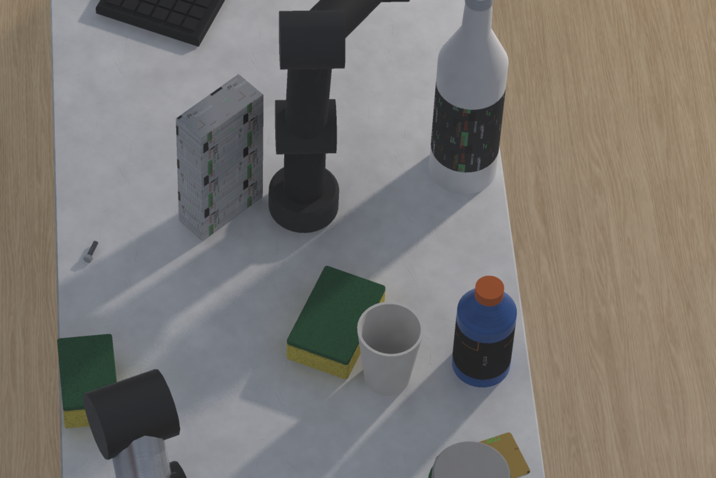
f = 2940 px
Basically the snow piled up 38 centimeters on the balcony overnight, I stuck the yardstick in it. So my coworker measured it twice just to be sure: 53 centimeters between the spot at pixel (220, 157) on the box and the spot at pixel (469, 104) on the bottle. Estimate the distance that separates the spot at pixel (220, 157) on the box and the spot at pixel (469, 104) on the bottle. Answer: 53 centimeters
